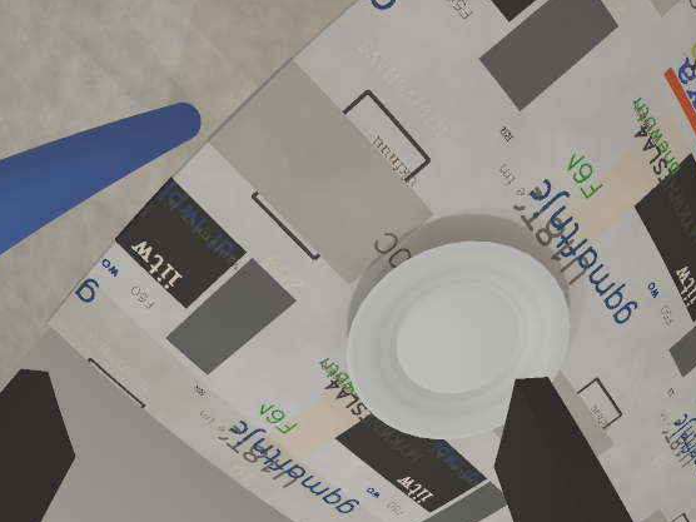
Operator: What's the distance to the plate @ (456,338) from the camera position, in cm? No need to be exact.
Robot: 35 cm
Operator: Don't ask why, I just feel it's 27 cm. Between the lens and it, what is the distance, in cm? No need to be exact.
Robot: 35 cm
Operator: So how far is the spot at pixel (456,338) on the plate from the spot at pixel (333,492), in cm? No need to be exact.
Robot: 18 cm
